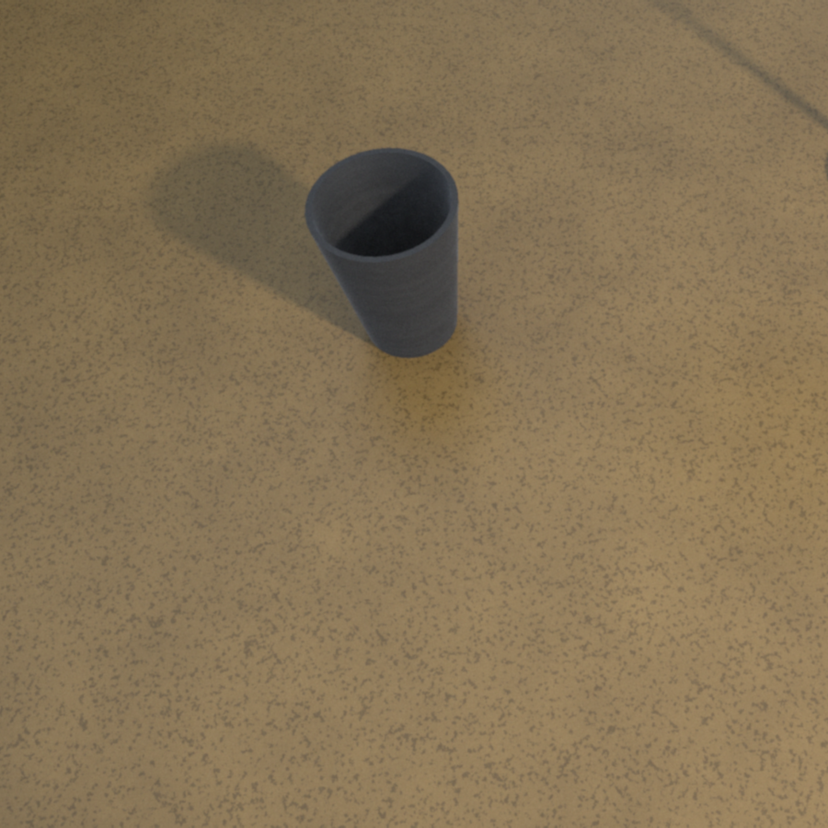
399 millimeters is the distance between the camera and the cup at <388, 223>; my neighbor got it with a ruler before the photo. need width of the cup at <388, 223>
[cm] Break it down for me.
Distance from the camera ≈ 39.9 cm (given)
Edge pixels: (321, 253), (457, 253)
Apparent size = 457 - 321 = 136 px
Focal length ≈ 900 px
True size = distance from the camera * apparent size / focal length = 39.9 * 136 / 900 = 6.0 cm
